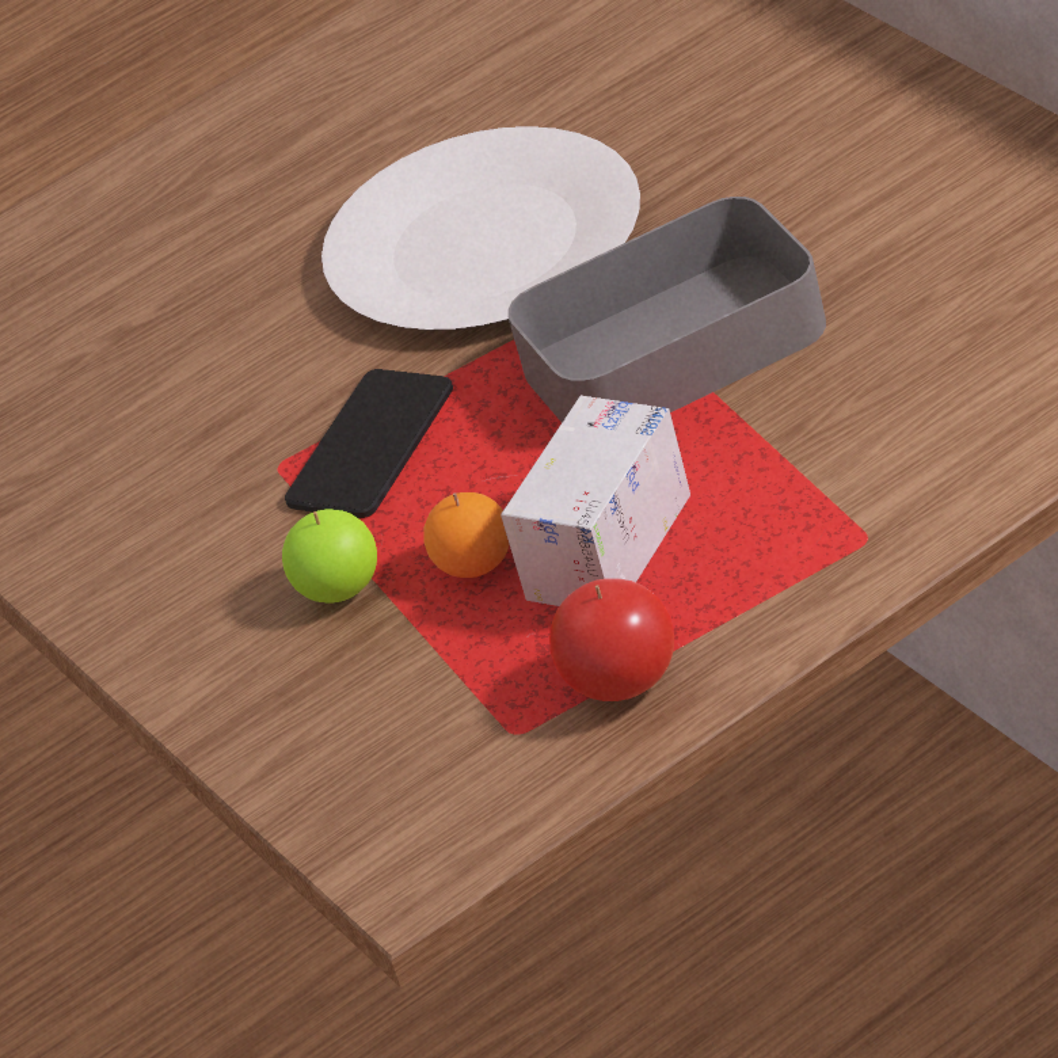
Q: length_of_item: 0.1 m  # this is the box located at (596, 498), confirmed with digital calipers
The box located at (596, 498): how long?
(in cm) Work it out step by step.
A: Real size = 10.0 cm (as stated)
No estimate is needed, so the answer is 10.0 cm.
